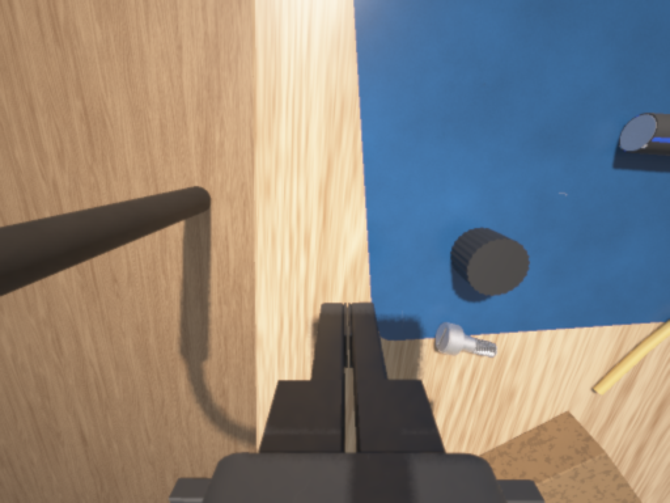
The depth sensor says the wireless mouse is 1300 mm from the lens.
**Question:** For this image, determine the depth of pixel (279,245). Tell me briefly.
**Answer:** 171 mm from the camera.

